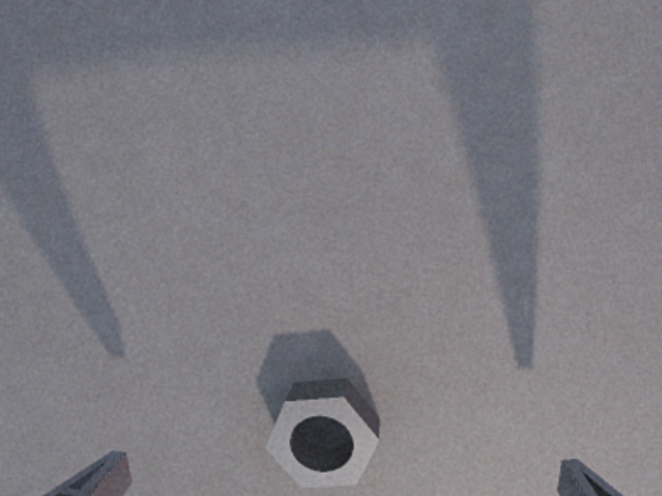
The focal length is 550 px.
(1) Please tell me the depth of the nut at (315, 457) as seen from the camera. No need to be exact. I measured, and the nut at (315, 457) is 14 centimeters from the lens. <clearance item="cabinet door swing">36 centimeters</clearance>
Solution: That's given as 14 centimeters.
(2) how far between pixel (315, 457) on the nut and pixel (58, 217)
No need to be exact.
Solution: 10 centimeters
